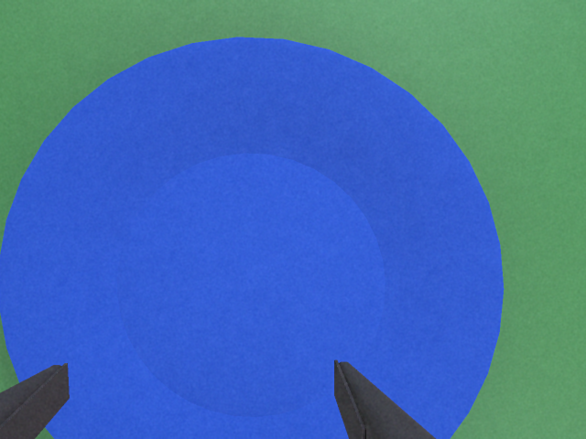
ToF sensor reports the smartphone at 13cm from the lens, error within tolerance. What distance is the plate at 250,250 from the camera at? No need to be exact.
22cm
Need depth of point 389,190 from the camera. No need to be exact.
22cm
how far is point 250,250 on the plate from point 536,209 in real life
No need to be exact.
14cm
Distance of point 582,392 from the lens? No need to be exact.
24cm
